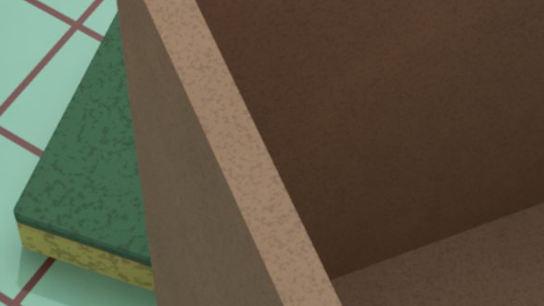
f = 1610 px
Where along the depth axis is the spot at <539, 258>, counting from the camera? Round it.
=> 0.59 m
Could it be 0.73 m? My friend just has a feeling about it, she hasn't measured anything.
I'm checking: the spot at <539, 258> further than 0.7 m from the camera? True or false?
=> false
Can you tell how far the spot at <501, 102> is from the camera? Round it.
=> 0.53 m
